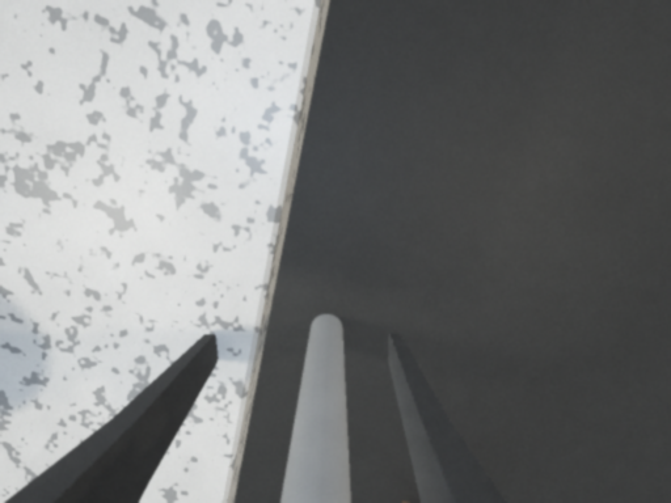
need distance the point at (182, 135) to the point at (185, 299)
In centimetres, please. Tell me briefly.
Close to 6.7 cm.

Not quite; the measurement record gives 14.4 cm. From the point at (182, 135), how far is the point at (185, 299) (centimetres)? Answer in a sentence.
It comes to 14.4 cm.

